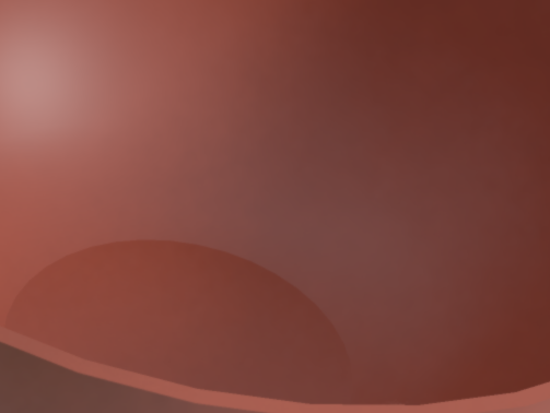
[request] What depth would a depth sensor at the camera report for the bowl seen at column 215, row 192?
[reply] ~381mm
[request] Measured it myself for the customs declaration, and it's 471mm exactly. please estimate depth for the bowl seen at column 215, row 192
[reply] 471mm
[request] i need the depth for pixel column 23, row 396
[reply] ~271mm
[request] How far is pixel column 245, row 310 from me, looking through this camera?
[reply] ~437mm
